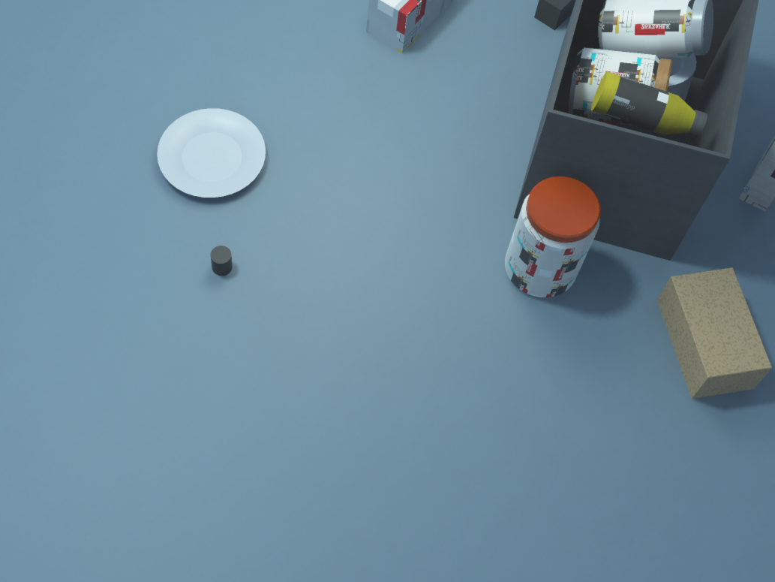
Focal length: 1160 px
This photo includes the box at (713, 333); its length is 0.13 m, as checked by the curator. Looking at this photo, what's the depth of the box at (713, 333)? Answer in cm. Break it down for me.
Physical size ≈ 13.0 cm (as stated)
Endpoints: (693, 273), (734, 391)
Size in the image = sqrt((734 - 693)^2 + (391 - 273)^2) = 125 px
Distance from the camera = focal length * physical size / size in the image = 1160 * 13.0 / 125 = 120.6 cm
